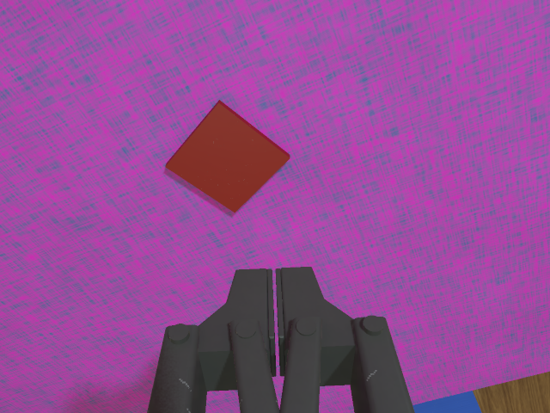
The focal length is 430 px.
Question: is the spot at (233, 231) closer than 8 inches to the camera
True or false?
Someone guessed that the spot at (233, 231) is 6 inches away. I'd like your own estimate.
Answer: False

